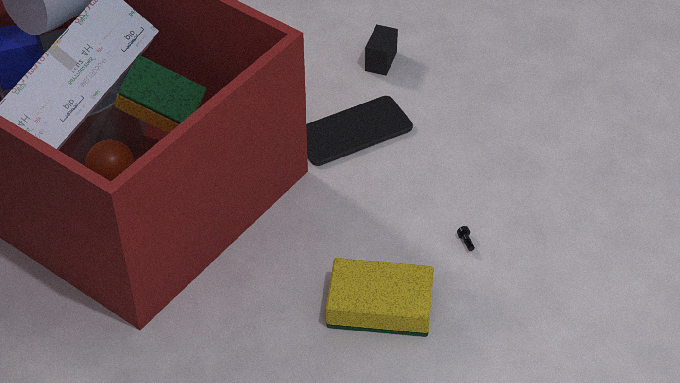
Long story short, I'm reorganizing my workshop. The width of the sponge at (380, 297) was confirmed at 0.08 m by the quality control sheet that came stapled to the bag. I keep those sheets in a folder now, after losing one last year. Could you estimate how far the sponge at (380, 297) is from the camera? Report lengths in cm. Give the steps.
Real size: about 8.0 cm, as given
Edges: (376, 332), (382, 262)
Size in pixels = sqrt((382 - 376)^2 + (332 - 262)^2) = 70 px
Focal length: about 1200 px
Depth = focal length * real size / size in pixels = 1200 * 8.0 / 70 = 137.1 cm
